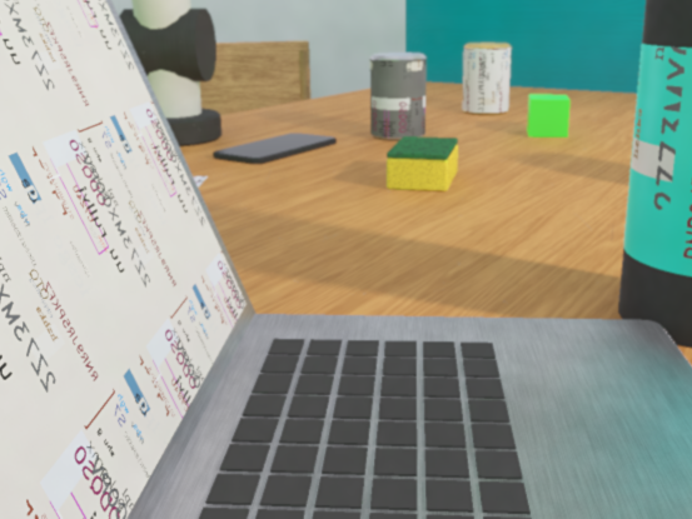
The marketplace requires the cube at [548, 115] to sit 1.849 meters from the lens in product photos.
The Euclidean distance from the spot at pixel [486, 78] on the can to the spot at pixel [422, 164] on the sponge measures 0.505 meters.
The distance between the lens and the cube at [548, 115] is 0.993 meters.
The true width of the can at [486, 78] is 0.071 meters.
